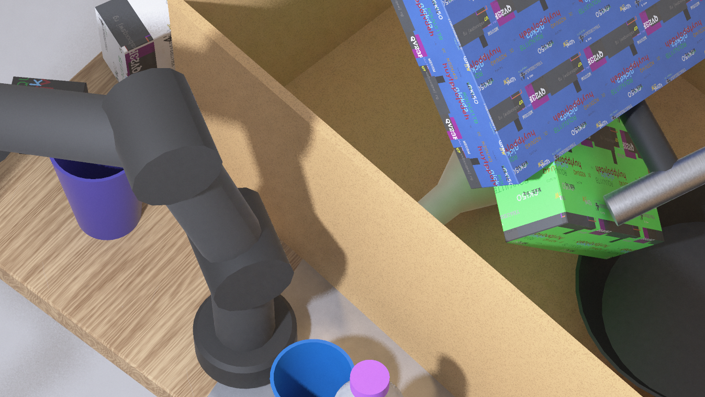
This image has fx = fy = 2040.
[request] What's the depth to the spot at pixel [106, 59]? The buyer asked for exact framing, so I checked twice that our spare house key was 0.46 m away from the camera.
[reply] ~1.91 m
